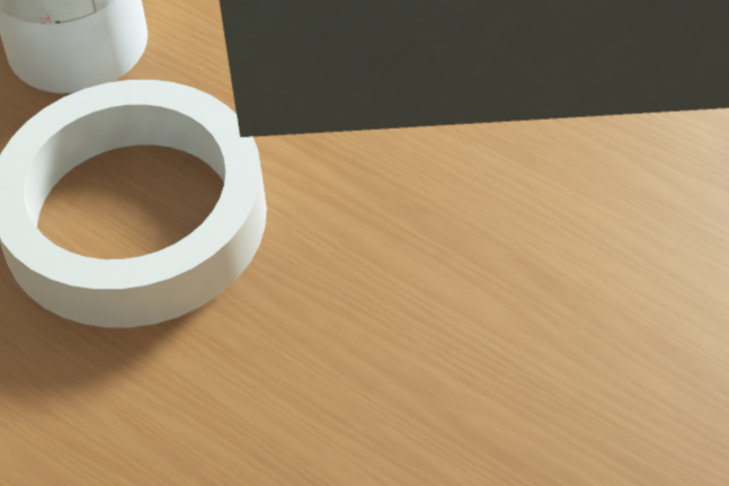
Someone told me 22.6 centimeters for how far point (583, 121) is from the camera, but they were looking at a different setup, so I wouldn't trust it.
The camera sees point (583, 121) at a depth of 64.8 centimeters.
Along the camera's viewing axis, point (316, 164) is 64 centimeters out.
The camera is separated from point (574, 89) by 49.1 centimeters.
